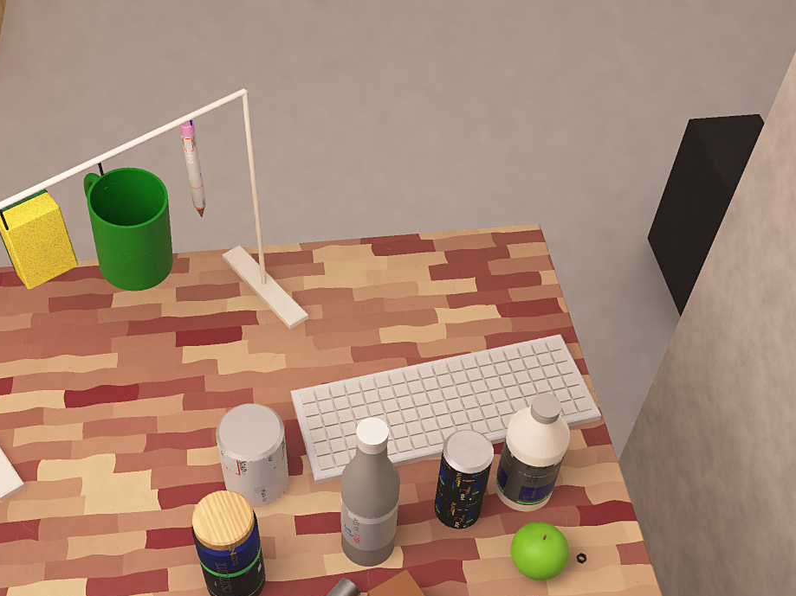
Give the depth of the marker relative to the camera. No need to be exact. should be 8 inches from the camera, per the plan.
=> 42 inches
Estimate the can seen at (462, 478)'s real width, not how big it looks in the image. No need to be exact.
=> 2 inches
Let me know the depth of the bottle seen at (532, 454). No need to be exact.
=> 40 inches
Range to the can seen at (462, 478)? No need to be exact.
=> 39 inches
